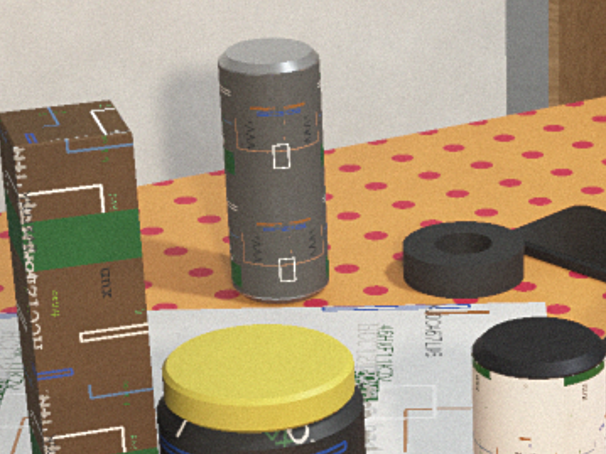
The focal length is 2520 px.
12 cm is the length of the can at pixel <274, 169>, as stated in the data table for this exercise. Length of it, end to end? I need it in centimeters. It's 12 cm, as stated.
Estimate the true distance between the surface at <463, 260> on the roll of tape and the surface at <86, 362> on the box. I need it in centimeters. I get 33.9 cm.
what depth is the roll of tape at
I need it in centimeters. That's 116.6 cm.
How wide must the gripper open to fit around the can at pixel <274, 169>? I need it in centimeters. 4.4 cm wide.
